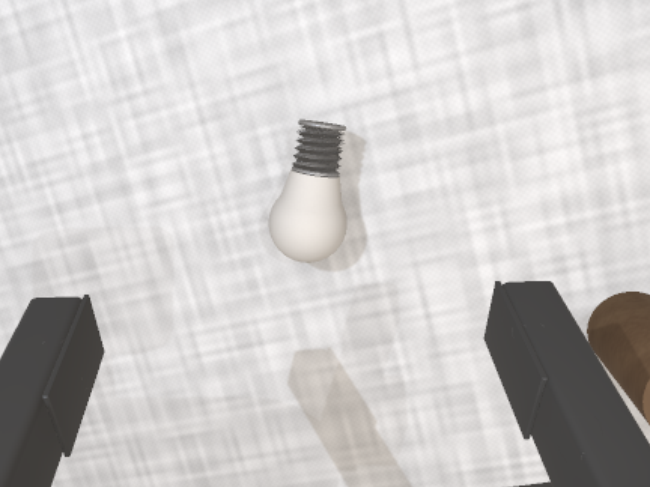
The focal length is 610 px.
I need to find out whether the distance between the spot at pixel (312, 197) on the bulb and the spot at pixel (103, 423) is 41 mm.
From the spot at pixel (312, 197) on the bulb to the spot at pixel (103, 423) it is 141 mm.
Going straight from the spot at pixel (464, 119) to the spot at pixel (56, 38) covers 153 mm.
